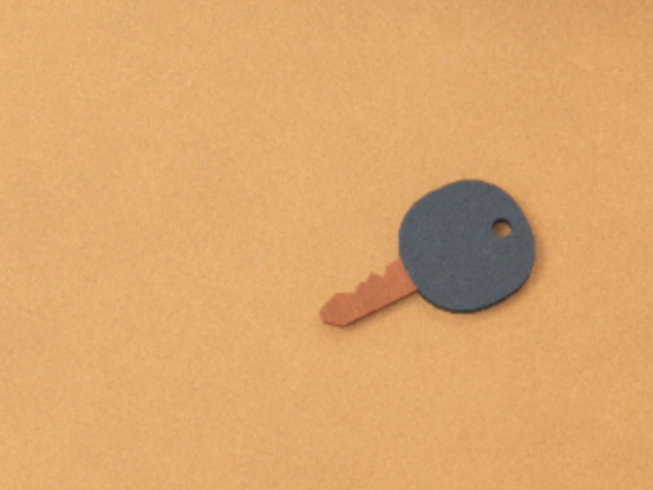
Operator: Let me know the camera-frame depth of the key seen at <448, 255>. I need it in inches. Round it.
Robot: 27 inches
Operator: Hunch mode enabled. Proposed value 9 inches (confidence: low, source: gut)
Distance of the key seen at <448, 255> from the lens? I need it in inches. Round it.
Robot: 27 inches
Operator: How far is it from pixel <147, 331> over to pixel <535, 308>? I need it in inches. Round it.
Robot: 3 inches
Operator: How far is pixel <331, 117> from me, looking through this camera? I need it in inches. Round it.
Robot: 28 inches
